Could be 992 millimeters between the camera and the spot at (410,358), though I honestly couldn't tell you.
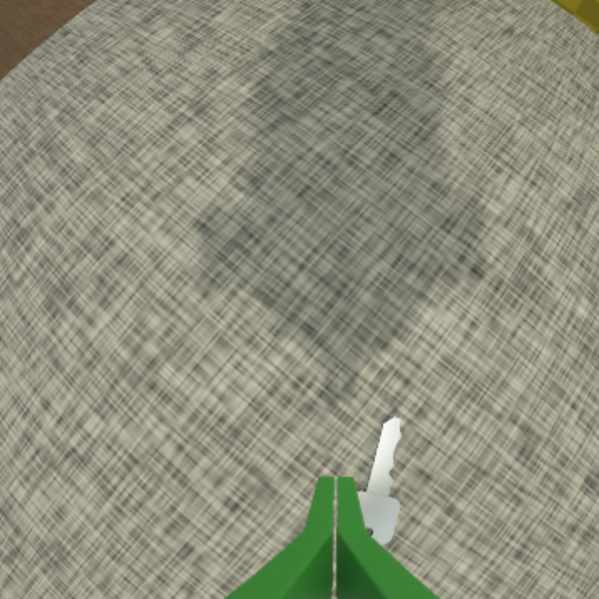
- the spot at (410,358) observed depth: 154 millimeters
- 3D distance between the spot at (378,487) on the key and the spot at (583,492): 89 millimeters
